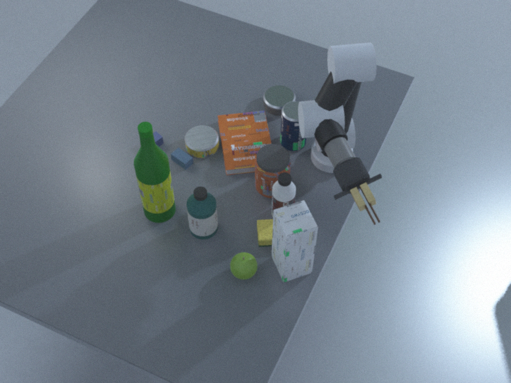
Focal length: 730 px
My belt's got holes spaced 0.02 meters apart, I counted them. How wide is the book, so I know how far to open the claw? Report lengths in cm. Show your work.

Distance from the camera ≈ 183.6 cm
Edge pixels: (221, 146), (270, 138)
Span in pixels = sqrt((270 - 221)^2 + (146 - 138)^2) = 50 px
Real span = distance from the camera * span in pixels / focal length = 183.6 * 50 / 730 = 12.6 cm
